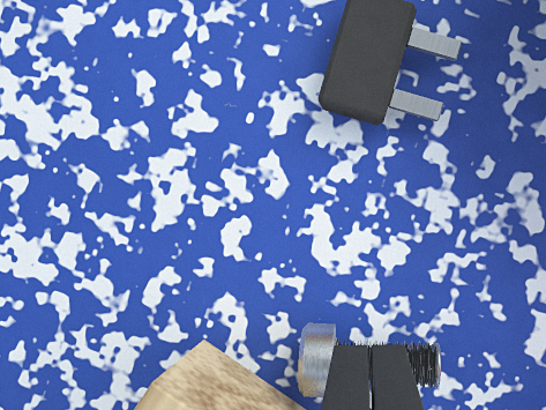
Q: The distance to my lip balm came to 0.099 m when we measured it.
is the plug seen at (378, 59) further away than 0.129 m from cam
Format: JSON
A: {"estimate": true}
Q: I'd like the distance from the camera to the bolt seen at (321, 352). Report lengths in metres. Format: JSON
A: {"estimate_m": 0.19}
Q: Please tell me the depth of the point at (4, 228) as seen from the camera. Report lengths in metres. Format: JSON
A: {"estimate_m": 0.233}
